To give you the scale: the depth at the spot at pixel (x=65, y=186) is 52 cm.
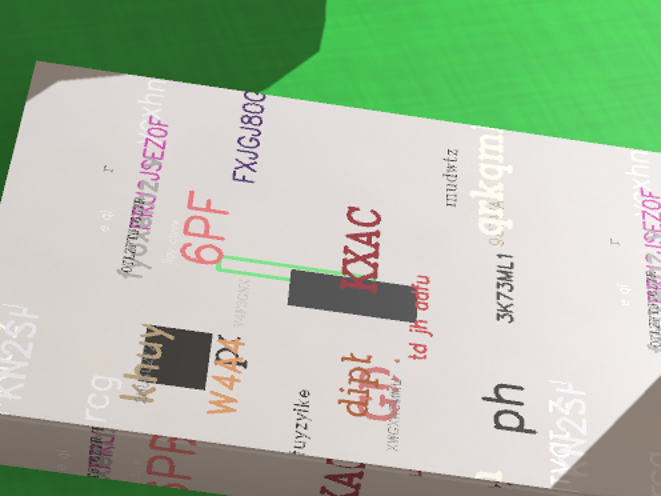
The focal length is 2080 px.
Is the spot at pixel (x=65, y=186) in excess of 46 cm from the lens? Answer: Yep.
